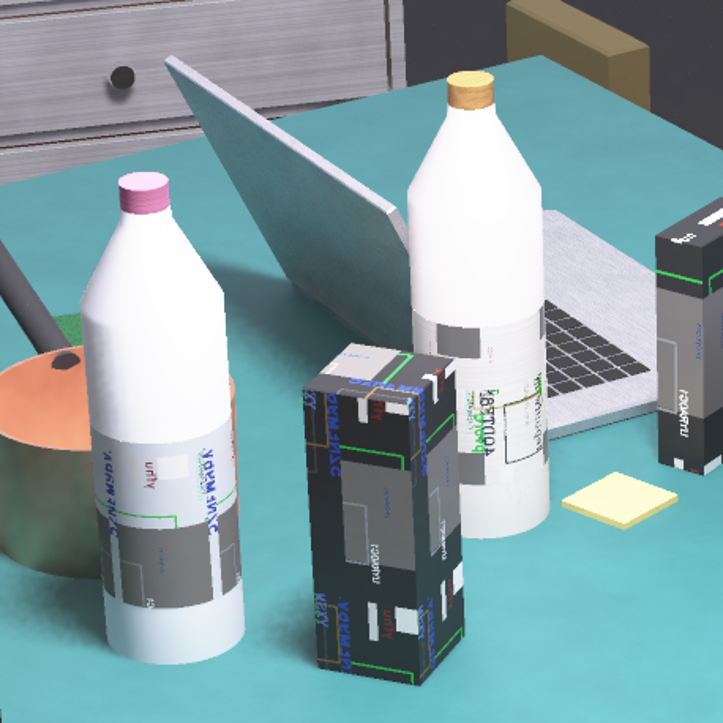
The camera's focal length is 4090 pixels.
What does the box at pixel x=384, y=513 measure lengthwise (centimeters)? Approx. 21 cm
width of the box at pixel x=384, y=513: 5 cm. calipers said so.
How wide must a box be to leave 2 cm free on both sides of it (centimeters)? 9 cm
